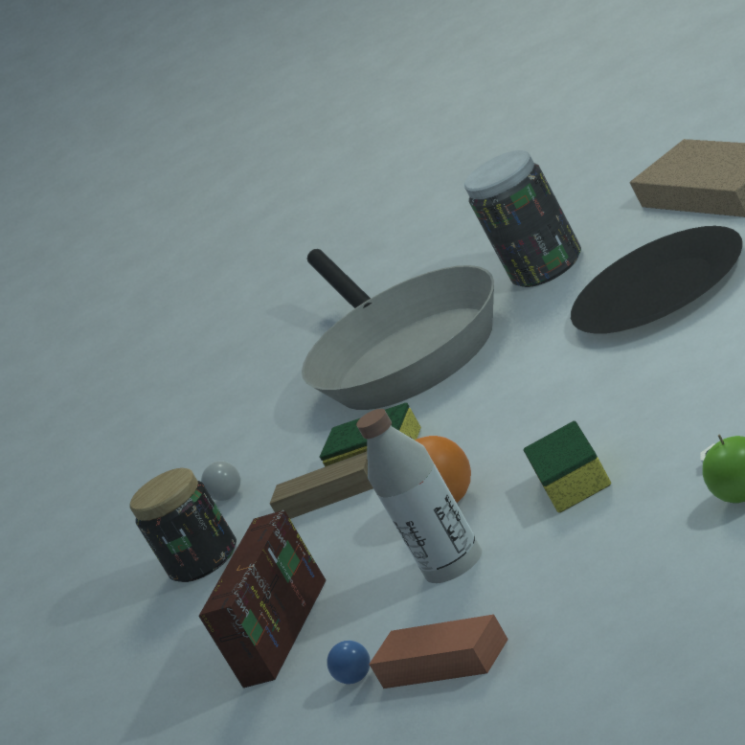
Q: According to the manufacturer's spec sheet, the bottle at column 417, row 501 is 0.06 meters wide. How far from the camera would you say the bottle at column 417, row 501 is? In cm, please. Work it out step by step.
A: True span ≈ 6.0 cm (as stated)
Opposite edges: (385, 510), (441, 478)
Span in pixels = √((441 - 385)² + (510 - 478)²) = 64 px
Focal length ≈ 2900 px
Depth = focal length · true span / span in pixels = 2900 · 6.0 / 64 = 271.9 cm
